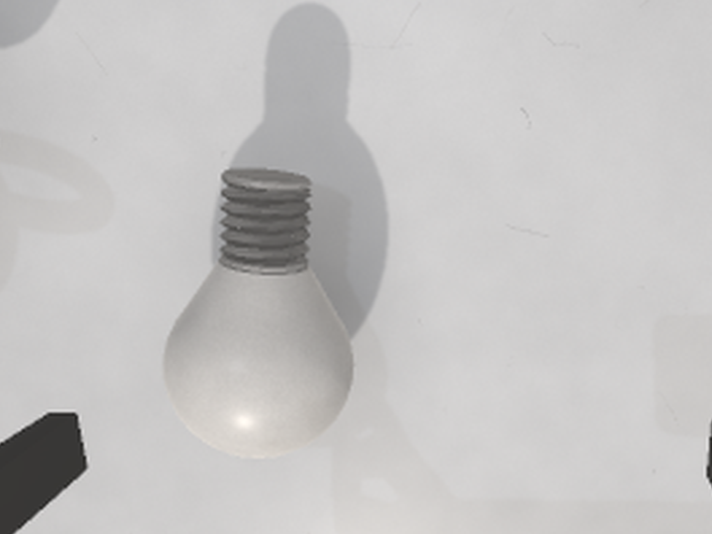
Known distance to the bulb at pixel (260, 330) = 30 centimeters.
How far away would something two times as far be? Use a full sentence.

That comes to 60 centimeters.

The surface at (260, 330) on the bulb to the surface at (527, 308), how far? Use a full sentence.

Going straight from the surface at (260, 330) on the bulb to the surface at (527, 308) covers 11.9 centimeters.

